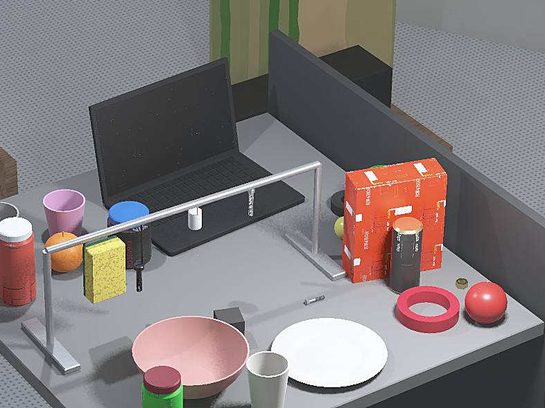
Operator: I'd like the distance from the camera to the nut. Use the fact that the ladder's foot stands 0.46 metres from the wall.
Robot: 4.04 metres
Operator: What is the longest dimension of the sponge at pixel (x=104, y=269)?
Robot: 0.11 metres
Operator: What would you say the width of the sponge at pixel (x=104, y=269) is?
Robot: 0.07 metres
